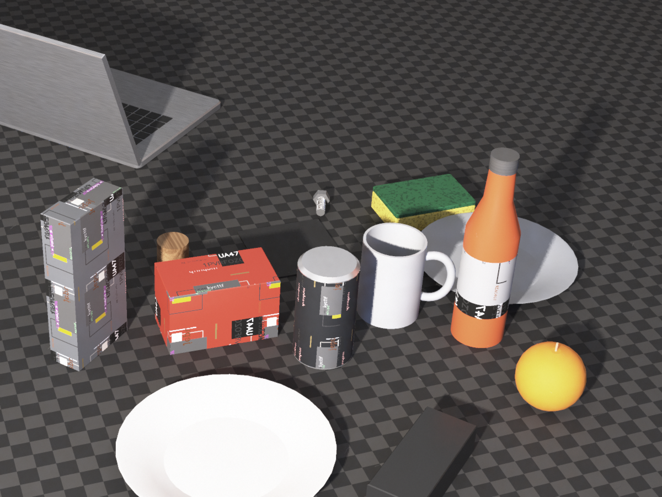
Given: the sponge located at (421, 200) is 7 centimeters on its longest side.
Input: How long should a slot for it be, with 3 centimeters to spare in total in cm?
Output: 10
